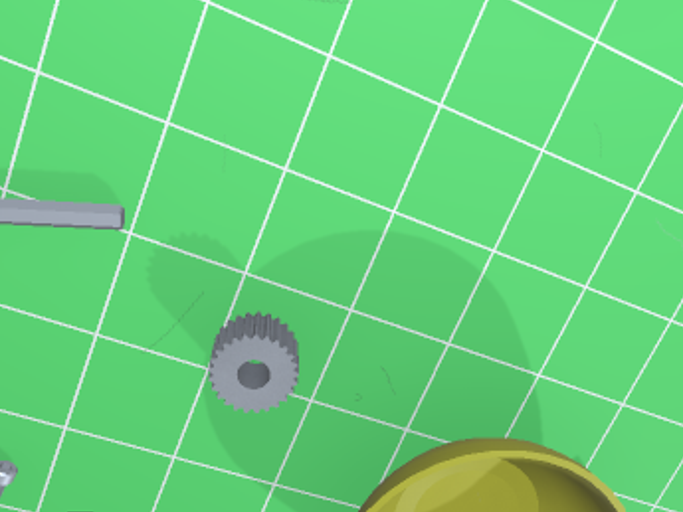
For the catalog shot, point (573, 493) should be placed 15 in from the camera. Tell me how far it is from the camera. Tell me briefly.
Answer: Around 12.7 in.
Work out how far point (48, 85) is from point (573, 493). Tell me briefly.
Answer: Roughly 9.9 in in a straight line.
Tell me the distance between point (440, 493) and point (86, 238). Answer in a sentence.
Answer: That's roughly 6.9 in.
